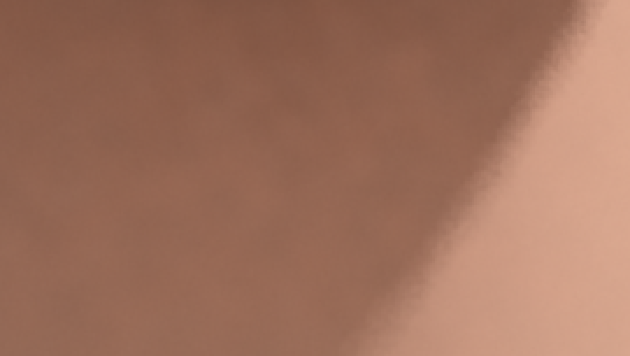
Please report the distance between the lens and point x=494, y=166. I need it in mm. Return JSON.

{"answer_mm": 47}

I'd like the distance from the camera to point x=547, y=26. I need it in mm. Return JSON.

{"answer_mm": 53}

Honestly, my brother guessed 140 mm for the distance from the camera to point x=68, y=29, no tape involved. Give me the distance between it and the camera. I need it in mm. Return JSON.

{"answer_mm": 65}

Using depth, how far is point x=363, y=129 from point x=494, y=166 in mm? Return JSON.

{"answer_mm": 13}

